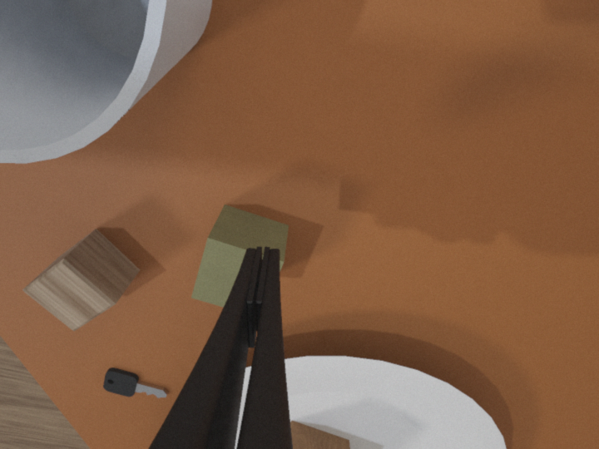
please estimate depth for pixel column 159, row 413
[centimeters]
The camera is 25.4 cm from pixel column 159, row 413.
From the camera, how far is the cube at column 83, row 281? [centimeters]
It's 16.8 cm away.
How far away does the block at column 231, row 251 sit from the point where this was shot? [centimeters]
Around 15.5 cm.
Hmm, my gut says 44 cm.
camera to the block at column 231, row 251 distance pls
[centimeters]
Somewhere near 15.5 cm.
